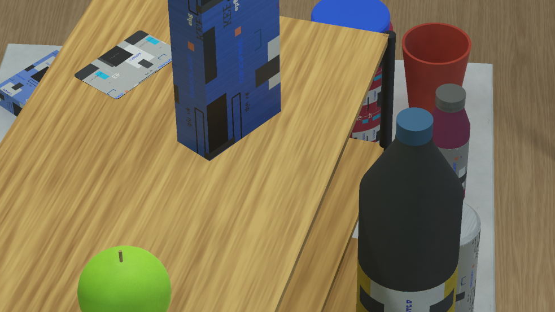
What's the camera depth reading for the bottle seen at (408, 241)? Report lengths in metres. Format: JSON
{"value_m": 1.42}
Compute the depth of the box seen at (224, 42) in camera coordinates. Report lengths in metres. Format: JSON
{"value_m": 1.35}
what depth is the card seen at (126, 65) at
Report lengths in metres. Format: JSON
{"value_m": 1.51}
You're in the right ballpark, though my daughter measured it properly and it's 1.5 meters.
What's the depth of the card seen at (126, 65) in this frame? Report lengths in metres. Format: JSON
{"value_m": 1.5}
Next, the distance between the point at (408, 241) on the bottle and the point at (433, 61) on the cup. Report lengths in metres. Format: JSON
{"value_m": 0.49}
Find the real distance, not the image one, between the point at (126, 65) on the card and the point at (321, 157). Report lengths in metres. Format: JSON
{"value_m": 0.21}
